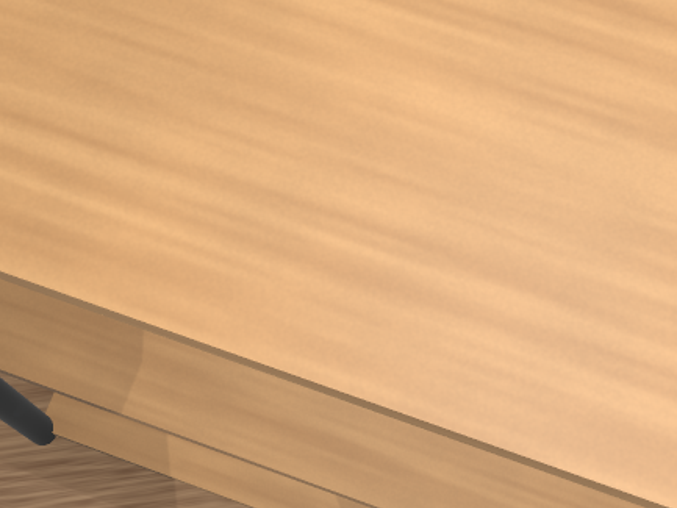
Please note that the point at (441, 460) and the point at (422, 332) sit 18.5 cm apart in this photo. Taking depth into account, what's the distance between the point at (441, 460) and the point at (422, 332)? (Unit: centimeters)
18.5 cm.

